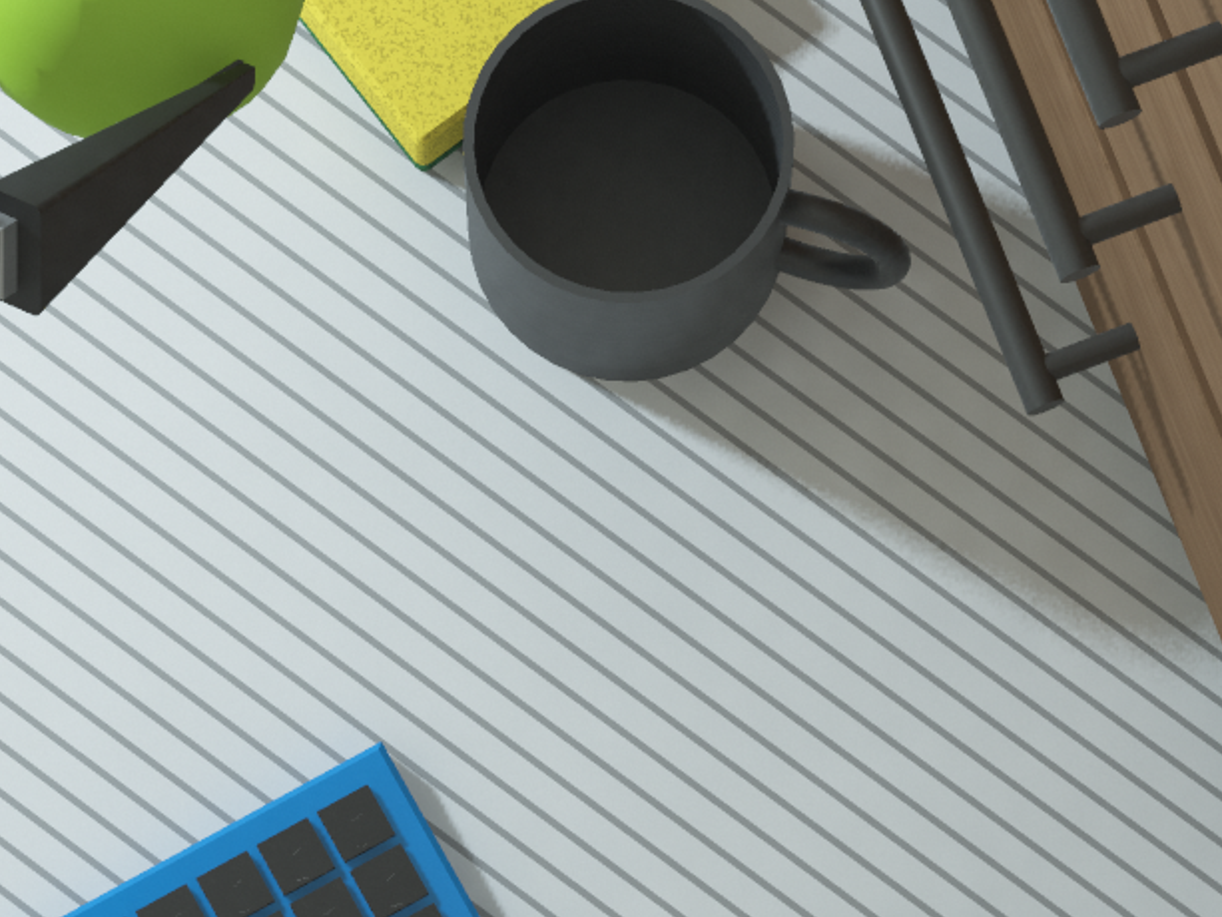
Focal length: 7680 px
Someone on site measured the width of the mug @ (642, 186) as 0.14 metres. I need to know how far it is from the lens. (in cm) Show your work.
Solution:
True size = 14.0 cm (your figure)
Edge pixels: (493, 310), (784, 96)
Size in pixels = √((784 − 493)² + (310 − 96)²) = 361 px
Depth = focal length × true size / size in pixels = 7680 × 14.0 / 361 = 297.8 cm
